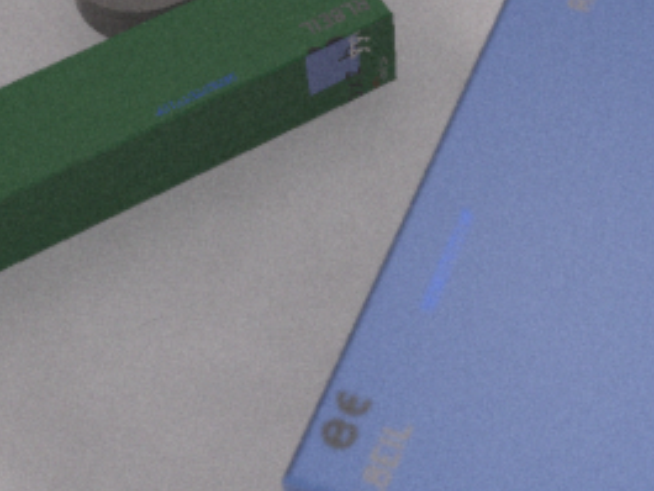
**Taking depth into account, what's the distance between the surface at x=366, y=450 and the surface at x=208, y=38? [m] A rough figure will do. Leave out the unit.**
0.38

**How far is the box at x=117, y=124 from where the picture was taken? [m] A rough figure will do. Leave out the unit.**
0.52

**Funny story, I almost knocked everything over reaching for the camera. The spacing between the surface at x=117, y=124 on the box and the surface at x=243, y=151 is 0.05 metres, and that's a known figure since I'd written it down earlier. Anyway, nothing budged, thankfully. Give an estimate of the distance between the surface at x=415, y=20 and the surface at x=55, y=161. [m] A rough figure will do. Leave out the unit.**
0.14

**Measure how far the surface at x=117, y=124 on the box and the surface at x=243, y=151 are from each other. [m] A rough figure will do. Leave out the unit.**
0.05

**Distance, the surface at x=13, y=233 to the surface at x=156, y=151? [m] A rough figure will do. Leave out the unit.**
0.05

